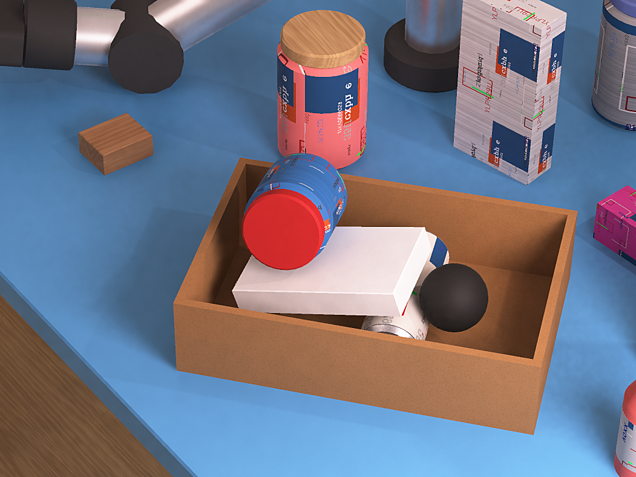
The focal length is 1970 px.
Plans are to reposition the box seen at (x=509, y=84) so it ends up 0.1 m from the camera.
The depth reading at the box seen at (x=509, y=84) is 1.8 m.
